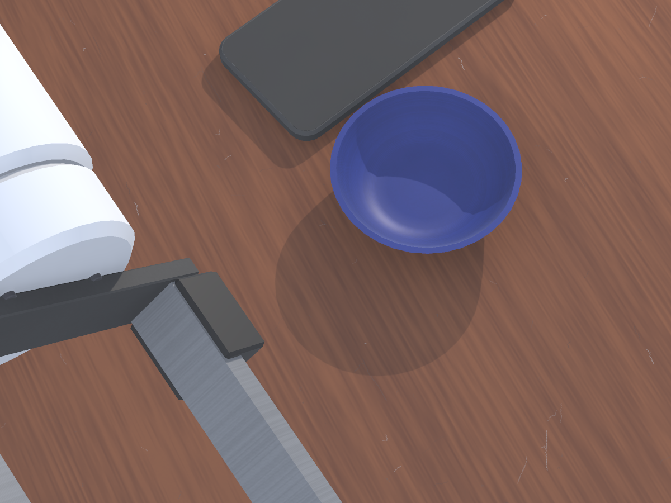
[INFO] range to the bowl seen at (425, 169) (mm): 742
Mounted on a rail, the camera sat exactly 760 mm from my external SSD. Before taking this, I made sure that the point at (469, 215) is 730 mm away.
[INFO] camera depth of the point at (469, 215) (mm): 730
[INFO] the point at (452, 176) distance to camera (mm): 741
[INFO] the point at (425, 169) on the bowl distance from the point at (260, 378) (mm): 133
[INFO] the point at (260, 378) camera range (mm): 702
